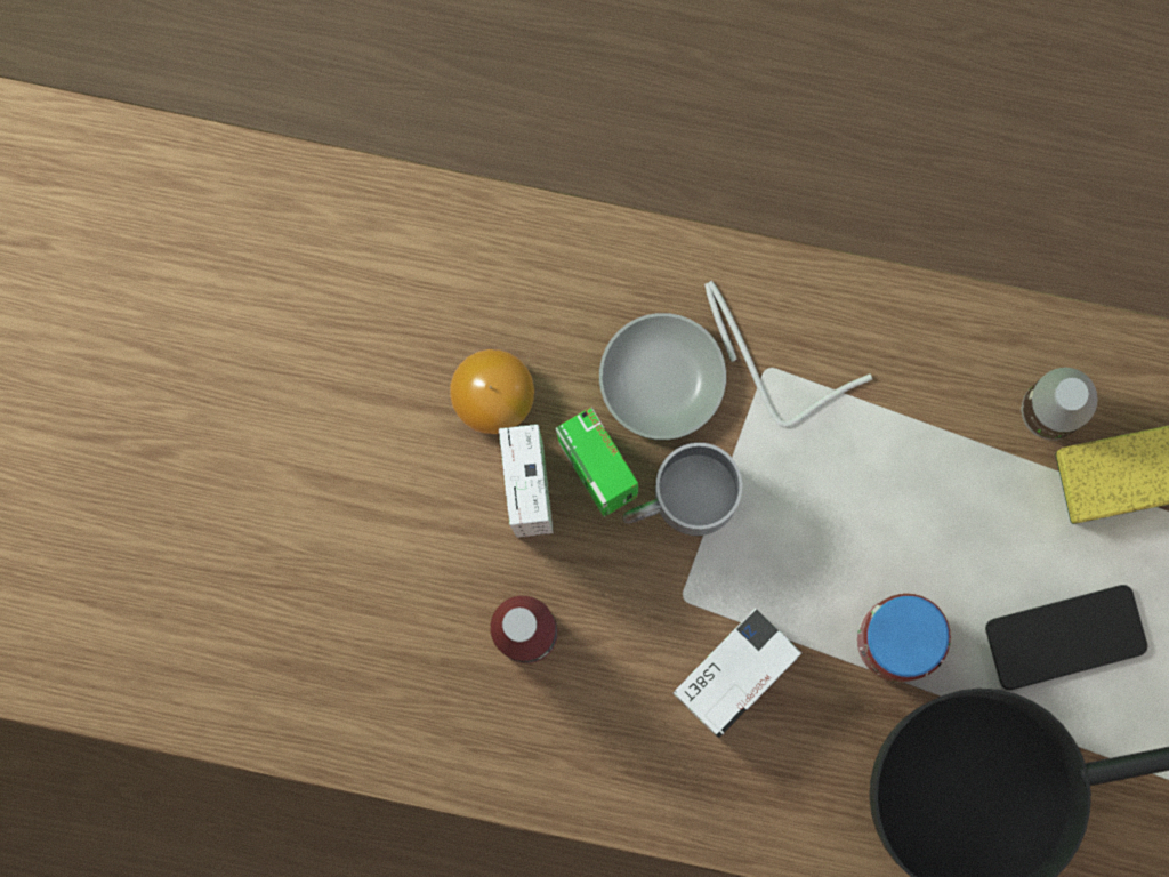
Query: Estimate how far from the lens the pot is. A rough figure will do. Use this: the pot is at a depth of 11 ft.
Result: 11 ft
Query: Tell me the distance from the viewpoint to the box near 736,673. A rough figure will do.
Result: 11 ft
